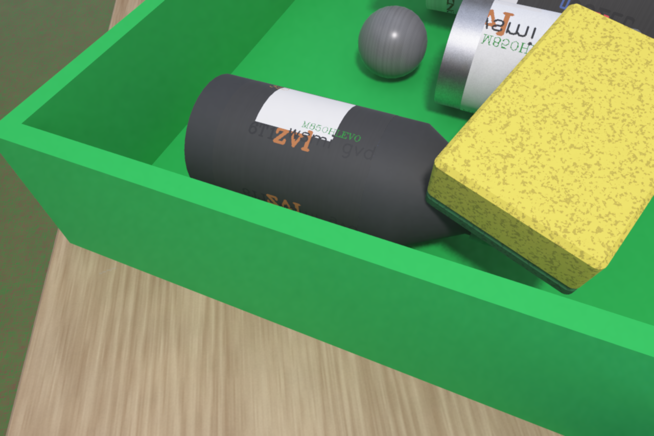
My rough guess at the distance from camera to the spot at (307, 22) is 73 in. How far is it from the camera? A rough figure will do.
Approximately 14 in.

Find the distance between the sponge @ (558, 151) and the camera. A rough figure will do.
The depth is 7 in.

